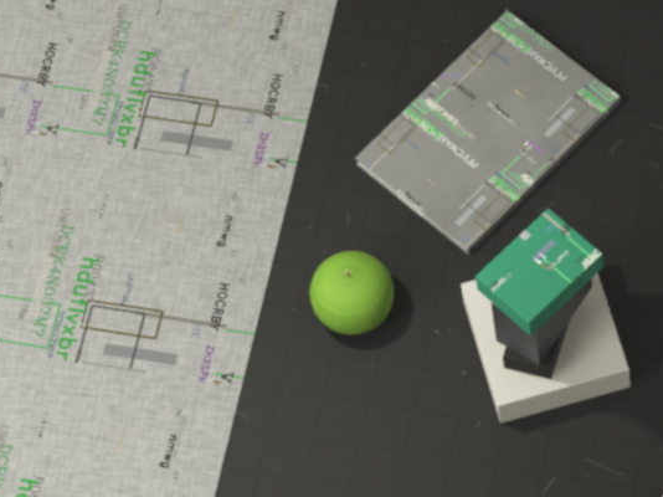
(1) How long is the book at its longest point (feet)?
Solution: Around 0.7 ft long.
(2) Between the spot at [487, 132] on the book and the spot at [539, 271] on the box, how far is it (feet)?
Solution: Roughly 0.9 ft.
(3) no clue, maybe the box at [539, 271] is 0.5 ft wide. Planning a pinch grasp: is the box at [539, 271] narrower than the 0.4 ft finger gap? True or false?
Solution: true
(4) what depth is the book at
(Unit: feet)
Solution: It's roughly 9.5 ft from the lens.
